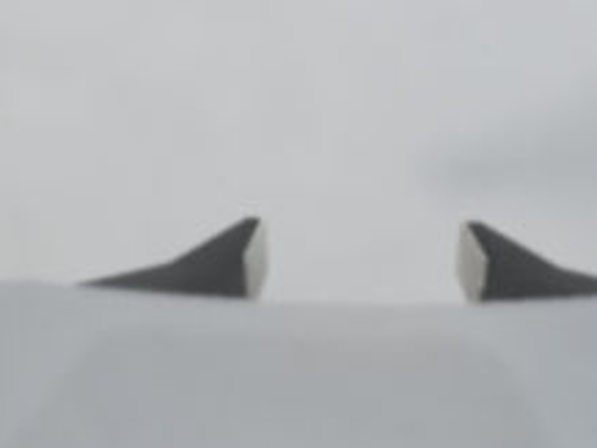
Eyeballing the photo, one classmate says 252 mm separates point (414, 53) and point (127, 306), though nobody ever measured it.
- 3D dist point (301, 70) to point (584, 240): 114 mm
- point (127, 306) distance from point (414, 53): 123 mm
